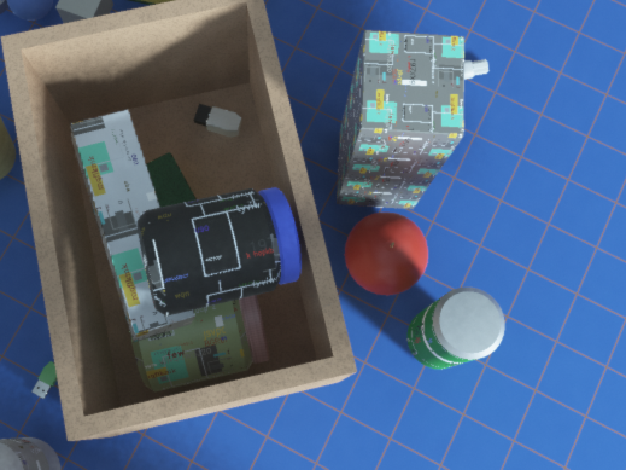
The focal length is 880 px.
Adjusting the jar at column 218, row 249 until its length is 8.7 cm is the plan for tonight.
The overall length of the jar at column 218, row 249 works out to 10.5 cm.
